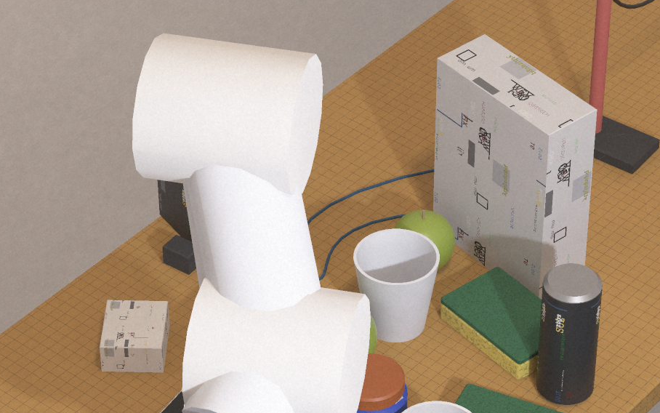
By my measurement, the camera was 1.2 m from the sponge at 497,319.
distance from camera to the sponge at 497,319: 1.2 m
